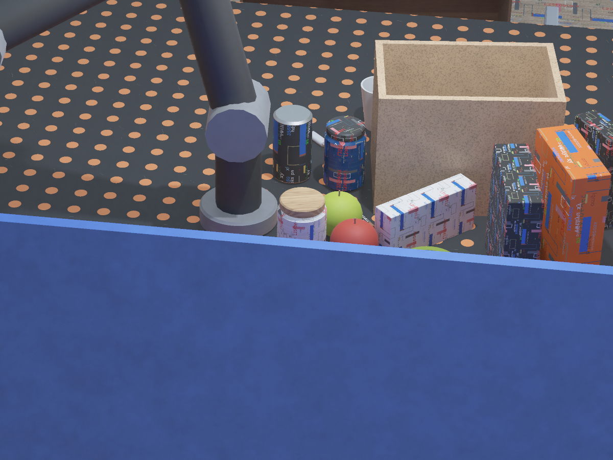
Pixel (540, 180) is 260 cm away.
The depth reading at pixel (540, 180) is 260 cm.
